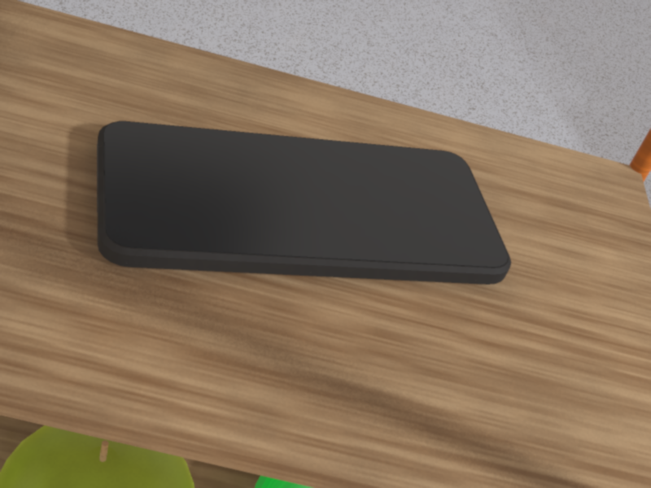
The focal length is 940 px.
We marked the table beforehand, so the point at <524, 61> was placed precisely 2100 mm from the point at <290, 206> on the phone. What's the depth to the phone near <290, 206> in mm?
336 mm.
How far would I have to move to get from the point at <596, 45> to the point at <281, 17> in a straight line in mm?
Straight line: 877 mm.
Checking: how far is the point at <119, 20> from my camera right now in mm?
2007 mm.
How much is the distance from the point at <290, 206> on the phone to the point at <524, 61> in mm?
I'll go with the given 2100 mm.
